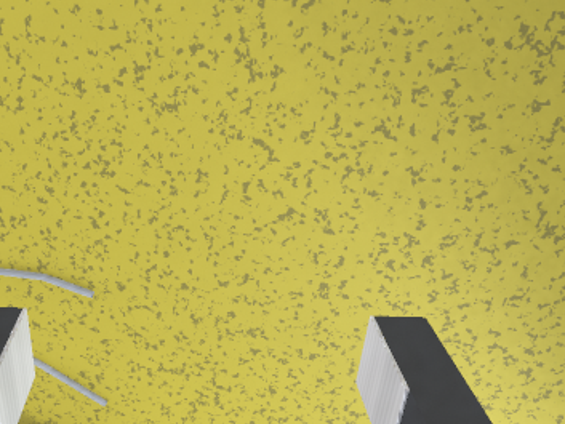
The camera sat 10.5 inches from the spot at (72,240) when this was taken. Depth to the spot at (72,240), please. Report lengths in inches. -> 10.5 inches
